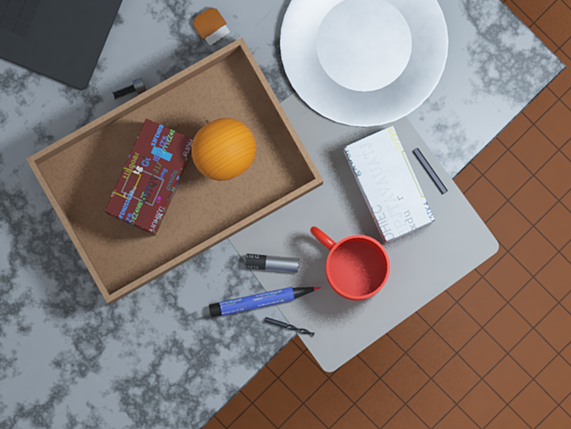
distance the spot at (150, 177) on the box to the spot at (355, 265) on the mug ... 0.28m.
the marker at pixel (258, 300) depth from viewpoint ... 4.25m.
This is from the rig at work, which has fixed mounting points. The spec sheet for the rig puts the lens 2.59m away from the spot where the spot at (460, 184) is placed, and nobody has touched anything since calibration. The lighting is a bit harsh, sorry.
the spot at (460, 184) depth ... 2.59m.
